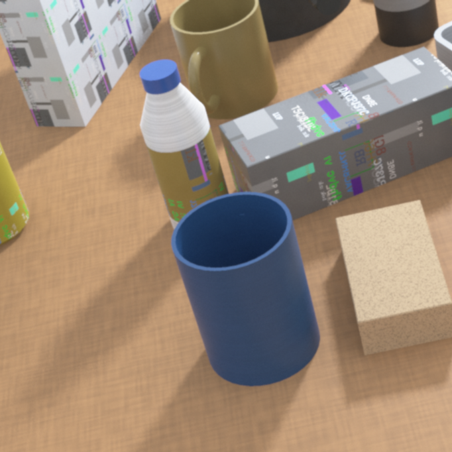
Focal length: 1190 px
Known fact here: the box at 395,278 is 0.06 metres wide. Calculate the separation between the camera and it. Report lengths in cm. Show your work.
Real size = 6.0 cm, as given
Edges: (349, 287), (441, 267)
Size in the image = sqrt((441 - 349)^2 + (287 - 267)^2) = 94 px
Distance = focal length * real size / size in the image = 1190 * 6.0 / 94 = 76.0 cm
